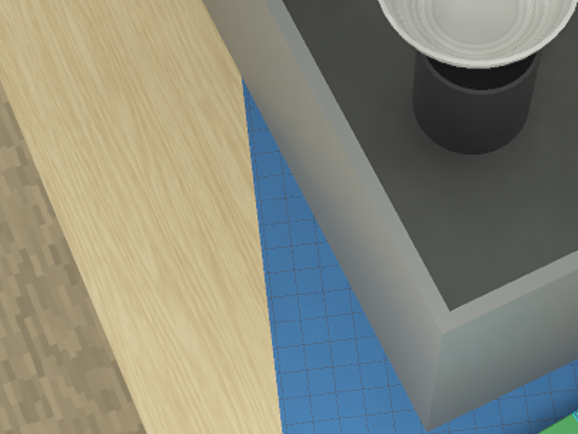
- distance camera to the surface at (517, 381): 1.221 m
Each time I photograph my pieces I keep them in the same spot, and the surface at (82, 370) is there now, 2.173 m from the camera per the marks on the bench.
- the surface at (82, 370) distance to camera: 2.173 m
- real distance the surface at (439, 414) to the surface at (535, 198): 0.176 m
